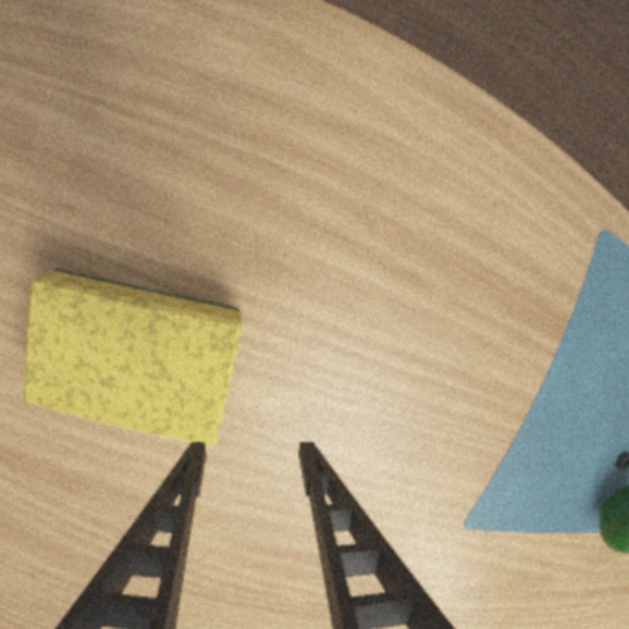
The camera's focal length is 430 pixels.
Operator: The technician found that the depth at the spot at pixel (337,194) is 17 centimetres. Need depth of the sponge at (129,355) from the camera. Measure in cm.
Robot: 14.6
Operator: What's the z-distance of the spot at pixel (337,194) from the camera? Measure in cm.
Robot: 17
